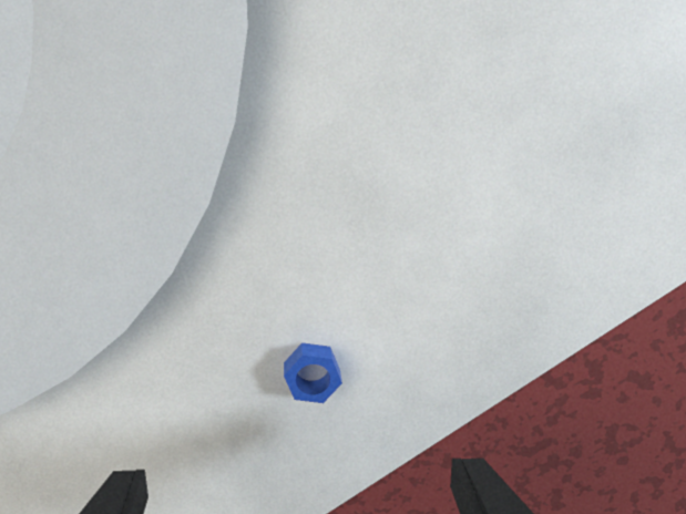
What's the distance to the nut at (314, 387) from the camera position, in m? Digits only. 0.201
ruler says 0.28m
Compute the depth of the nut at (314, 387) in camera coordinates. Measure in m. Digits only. 0.28
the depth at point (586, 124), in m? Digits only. 0.256
